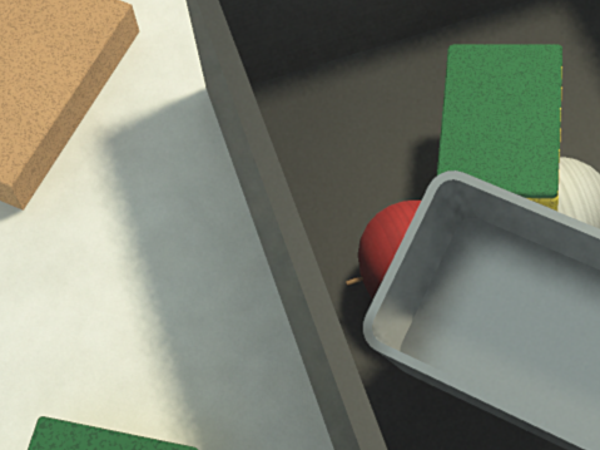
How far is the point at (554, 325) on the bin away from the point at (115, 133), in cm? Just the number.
33.3

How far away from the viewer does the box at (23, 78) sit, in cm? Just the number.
83.9

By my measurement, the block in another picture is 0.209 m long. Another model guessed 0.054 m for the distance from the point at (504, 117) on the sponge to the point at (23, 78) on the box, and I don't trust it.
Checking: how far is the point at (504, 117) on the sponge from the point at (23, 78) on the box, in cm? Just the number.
32.3

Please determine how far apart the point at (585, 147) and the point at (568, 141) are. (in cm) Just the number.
1.2

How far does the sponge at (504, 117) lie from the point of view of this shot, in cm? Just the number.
73.1

